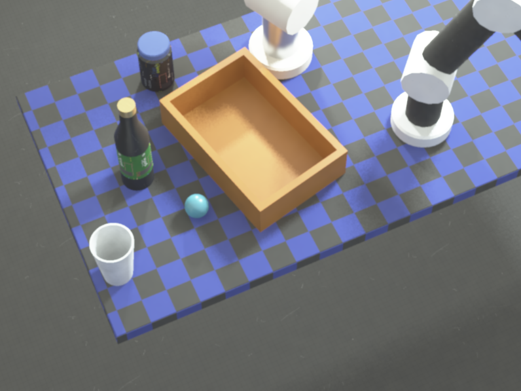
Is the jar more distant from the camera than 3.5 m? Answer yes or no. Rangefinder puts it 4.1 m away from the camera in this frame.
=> yes
